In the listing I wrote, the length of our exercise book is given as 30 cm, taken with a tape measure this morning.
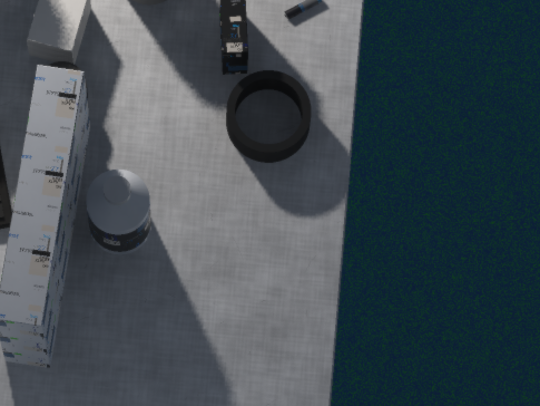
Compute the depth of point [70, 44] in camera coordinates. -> 414 cm
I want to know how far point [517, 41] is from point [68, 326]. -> 100 cm
